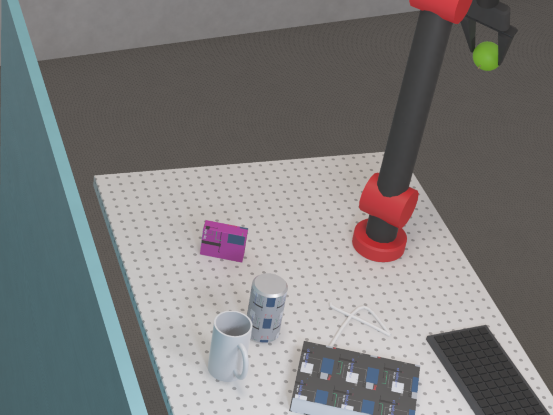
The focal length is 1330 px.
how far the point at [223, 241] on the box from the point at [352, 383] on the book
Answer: 1.4 feet
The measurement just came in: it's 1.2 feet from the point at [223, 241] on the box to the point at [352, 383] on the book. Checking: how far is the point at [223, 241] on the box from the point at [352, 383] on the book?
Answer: 1.2 feet
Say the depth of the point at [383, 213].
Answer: 7.5 feet
